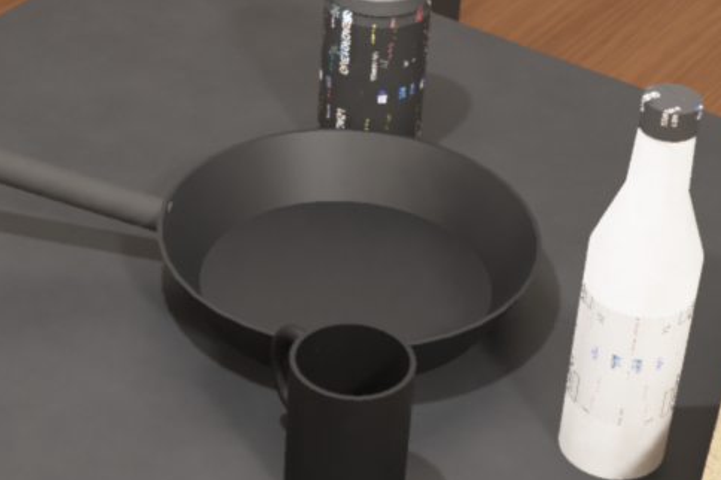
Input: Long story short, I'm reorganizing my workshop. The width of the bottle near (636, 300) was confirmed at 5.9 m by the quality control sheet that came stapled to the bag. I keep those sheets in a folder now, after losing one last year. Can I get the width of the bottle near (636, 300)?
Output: 5.9 m can't be right. It looks like about 5.9 centimetres.
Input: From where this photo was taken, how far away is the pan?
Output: 125.8 centimetres
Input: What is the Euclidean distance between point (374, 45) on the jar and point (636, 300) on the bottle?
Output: 32.9 centimetres
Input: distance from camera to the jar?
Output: 126.2 centimetres
